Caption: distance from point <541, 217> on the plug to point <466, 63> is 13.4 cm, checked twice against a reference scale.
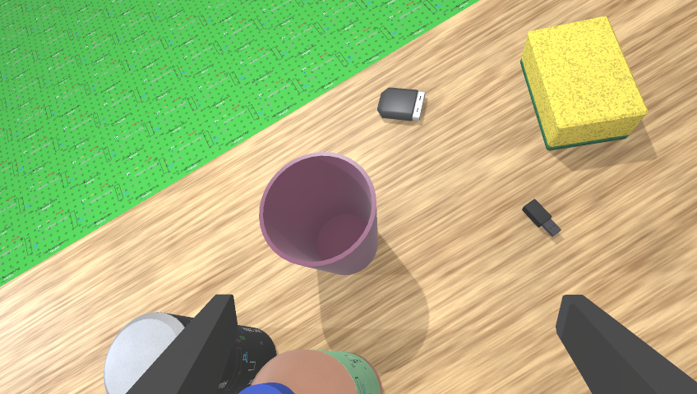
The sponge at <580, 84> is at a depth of 25.1 cm.
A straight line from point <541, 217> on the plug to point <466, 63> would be 13.4 cm long.
